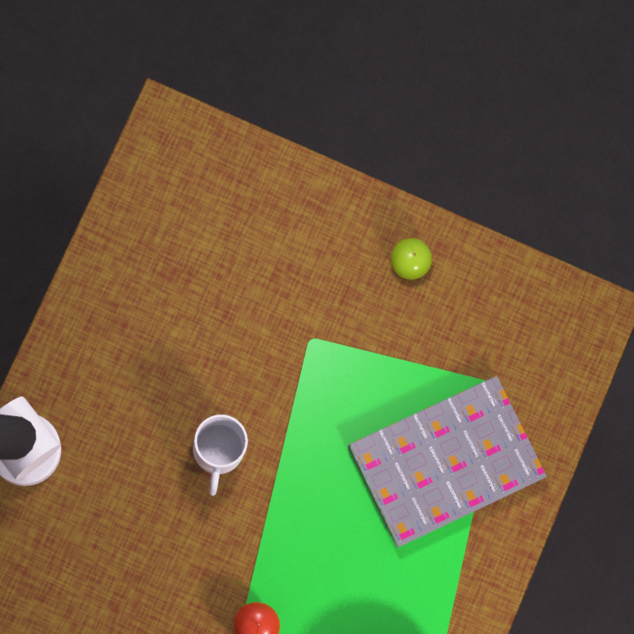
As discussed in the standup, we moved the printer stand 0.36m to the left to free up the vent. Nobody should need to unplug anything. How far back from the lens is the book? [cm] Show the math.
True span ≈ 24.0 cm
Opposite edges: (372, 496), (520, 426)
Apparent span = √((520 − 372)² + (496 − 426)²) = 164 px
Focal length ≈ 1750 px
Depth = focal length × true span ÷ apparent span = 1750 × 24.0 ÷ 164 = 256.1 cm
